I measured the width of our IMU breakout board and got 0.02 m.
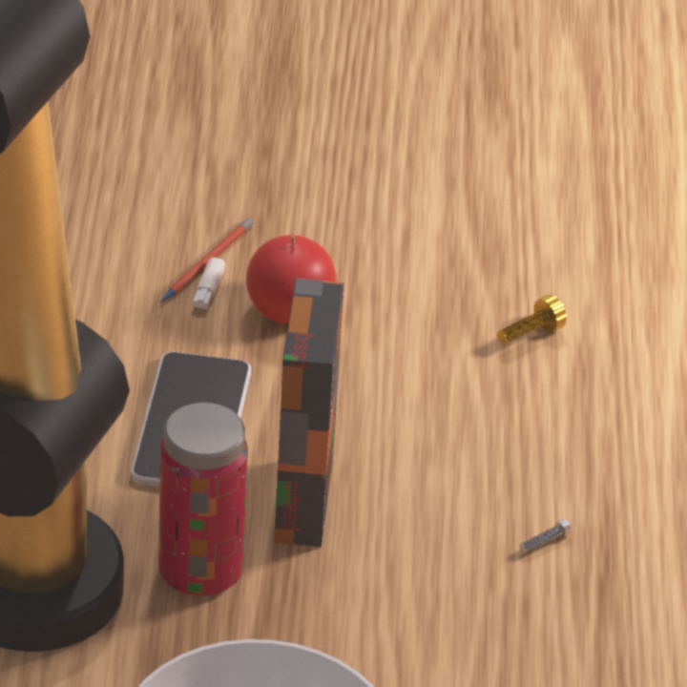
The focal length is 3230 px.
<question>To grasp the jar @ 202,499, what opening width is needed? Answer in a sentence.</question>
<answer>The physical width of the jar @ 202,499 comes out to 0.06 m.</answer>
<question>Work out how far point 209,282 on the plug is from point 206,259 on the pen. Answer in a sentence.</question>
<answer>Between point 209,282 on the plug and point 206,259 on the pen, the distance is 0.04 m.</answer>
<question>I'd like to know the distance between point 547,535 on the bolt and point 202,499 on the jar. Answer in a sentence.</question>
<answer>Measured point to point, point 547,535 on the bolt and point 202,499 on the jar are 0.28 m apart.</answer>
